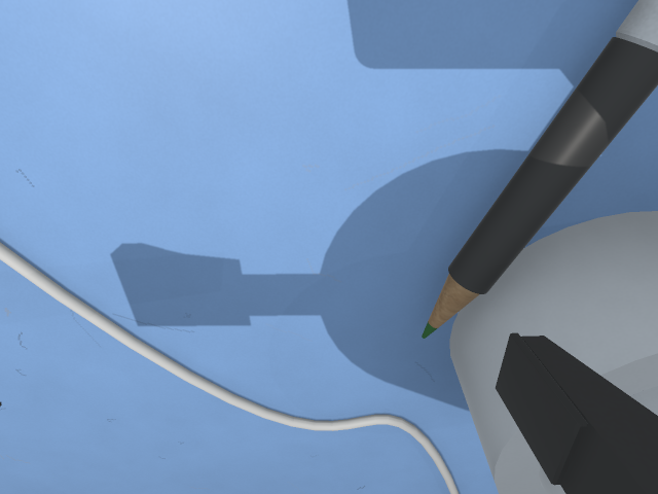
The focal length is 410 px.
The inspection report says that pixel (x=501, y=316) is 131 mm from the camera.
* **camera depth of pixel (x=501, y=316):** 131 mm.
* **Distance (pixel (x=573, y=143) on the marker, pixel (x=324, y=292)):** 85 mm.
